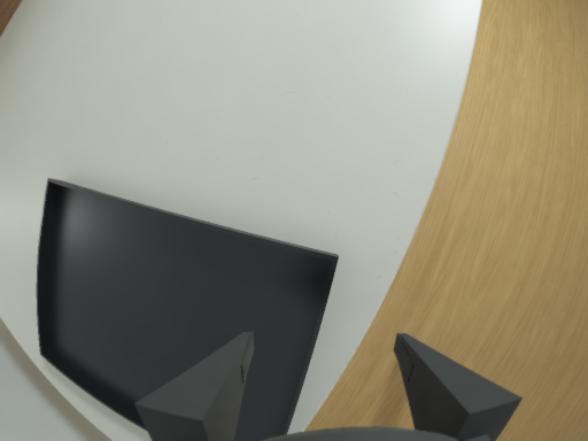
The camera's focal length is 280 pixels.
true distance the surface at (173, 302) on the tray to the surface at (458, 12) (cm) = 38.1
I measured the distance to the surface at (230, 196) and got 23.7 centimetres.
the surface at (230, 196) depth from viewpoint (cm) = 23.7
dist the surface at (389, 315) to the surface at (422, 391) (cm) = 102.9
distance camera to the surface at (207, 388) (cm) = 7.3
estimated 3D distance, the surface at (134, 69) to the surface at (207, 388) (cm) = 33.2
